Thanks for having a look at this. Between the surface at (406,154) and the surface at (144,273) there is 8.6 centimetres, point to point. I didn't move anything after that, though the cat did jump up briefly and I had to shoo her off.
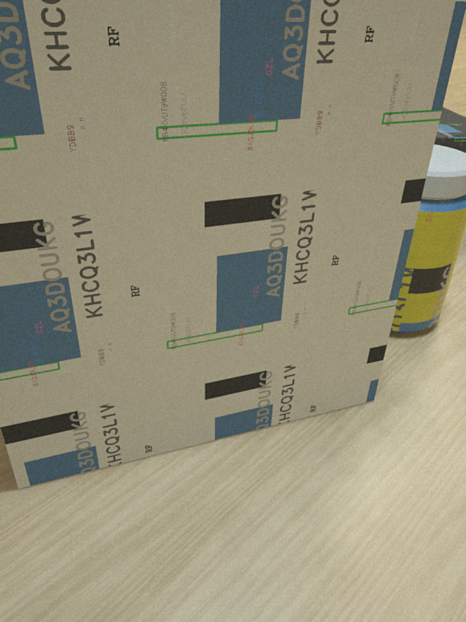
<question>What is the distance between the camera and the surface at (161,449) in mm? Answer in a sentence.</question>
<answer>That's 190 millimeters.</answer>
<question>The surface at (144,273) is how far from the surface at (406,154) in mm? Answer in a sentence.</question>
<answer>I'll go with the given 86 millimeters.</answer>
